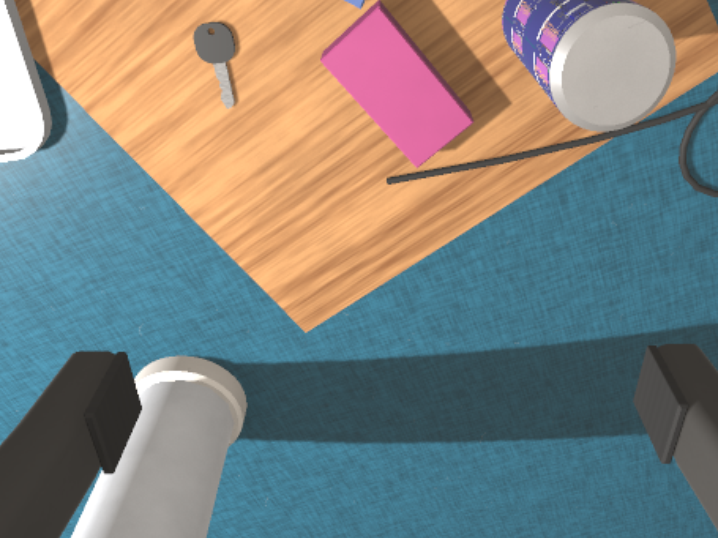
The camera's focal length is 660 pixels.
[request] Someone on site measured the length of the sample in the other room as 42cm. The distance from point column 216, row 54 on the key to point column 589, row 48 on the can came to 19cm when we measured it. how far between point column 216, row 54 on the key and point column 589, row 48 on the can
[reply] I get 19cm.
